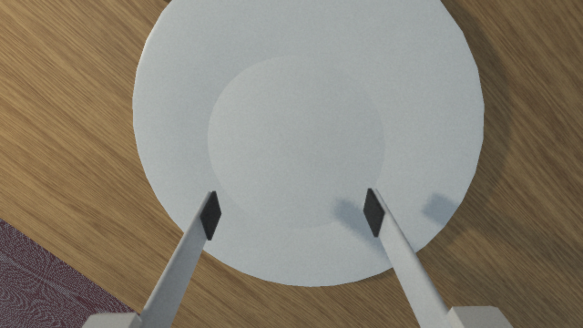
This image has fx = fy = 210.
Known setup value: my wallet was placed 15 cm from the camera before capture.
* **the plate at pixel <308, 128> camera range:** 16.7 cm
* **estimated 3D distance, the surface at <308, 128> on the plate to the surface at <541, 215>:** 20.1 cm
